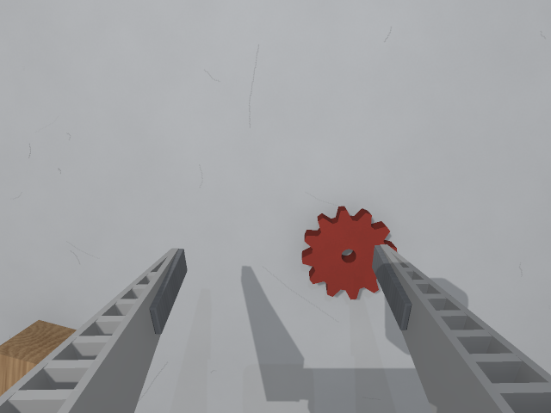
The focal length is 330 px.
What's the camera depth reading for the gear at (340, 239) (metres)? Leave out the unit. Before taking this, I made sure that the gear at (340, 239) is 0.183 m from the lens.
0.183

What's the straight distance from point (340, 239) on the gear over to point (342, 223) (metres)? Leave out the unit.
0.009

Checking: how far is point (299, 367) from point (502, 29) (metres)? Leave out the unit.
0.225

